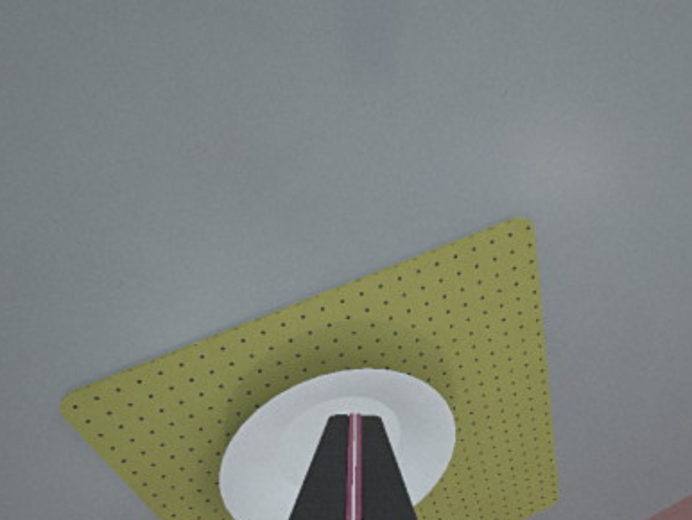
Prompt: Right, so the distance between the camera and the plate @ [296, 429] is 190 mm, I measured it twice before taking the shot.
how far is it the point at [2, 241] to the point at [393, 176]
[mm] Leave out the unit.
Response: 129

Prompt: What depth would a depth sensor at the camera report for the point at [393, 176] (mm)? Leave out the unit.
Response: 157

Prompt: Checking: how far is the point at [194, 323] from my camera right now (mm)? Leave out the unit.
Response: 164

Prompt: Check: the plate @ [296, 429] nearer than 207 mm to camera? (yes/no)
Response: Yes.

